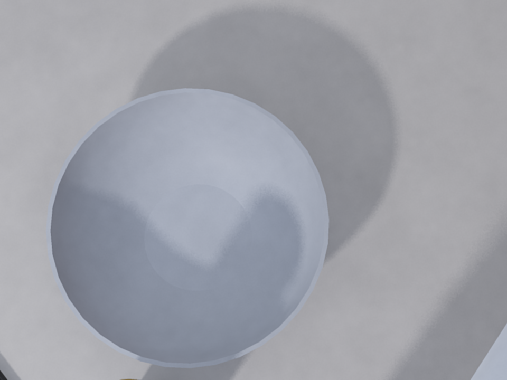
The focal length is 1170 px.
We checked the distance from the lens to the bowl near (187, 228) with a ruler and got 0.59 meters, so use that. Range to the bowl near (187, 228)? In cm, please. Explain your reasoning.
Distance from the camera = 59.0 cm (given)
So the depth is 59.0 cm.
